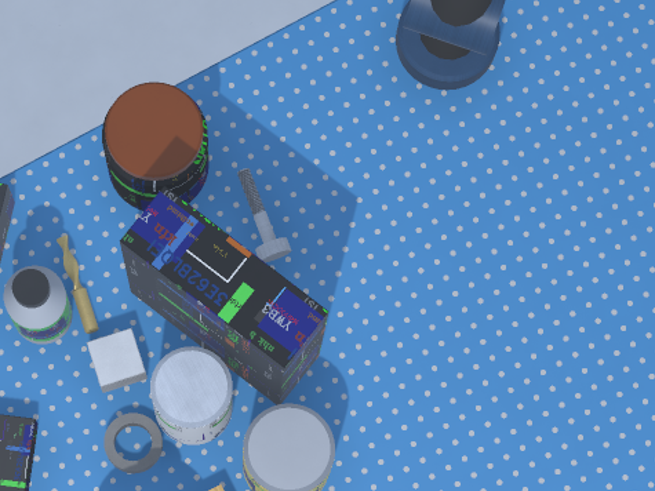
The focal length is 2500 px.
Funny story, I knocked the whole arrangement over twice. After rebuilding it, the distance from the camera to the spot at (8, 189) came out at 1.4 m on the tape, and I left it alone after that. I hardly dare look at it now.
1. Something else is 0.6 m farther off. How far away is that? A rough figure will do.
2 m
